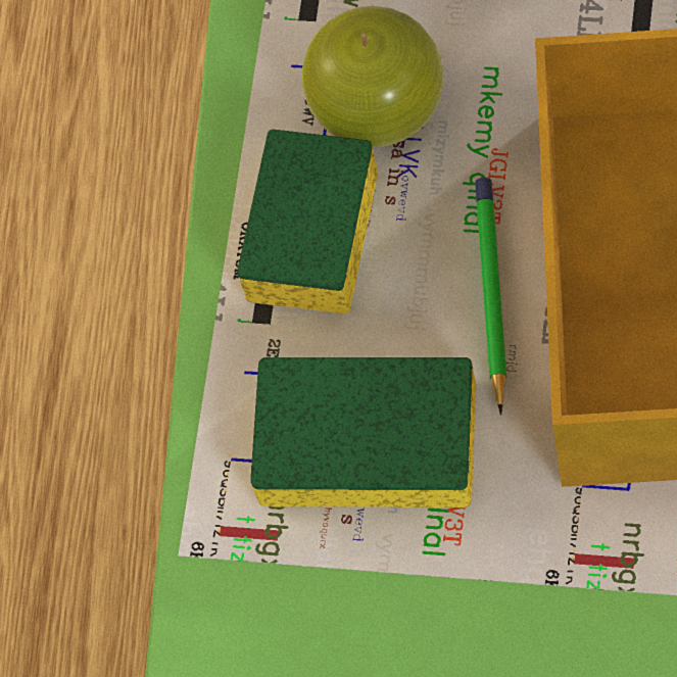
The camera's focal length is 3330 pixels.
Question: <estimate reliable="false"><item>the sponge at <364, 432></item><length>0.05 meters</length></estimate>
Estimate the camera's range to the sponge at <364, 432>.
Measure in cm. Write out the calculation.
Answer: True size ≈ 11.7 cm
Edges: (253, 432), (474, 432)
Apparent size = 474 - 253 = 221 px
Depth = focal length × true size / apparent size = 3330 × 11.7 / 221 = 176.3 cm
